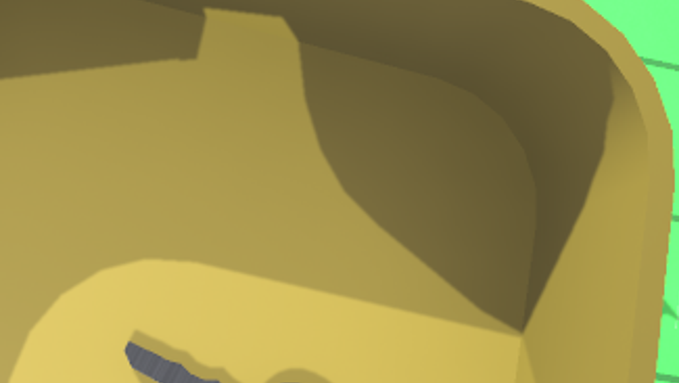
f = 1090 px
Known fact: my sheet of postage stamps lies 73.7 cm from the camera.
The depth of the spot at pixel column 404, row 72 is 23.5 cm.
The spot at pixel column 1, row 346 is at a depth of 20.1 cm.
